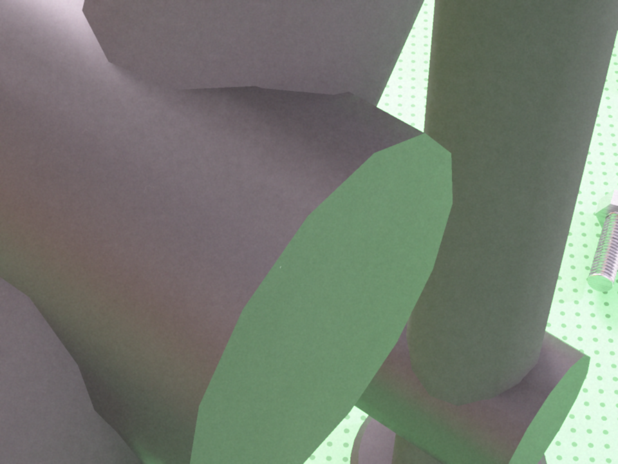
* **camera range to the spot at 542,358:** 554 millimeters.
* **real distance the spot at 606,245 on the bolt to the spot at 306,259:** 593 millimeters.
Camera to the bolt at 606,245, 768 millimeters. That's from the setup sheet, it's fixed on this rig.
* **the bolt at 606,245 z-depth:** 768 millimeters.
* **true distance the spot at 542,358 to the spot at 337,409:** 316 millimeters.
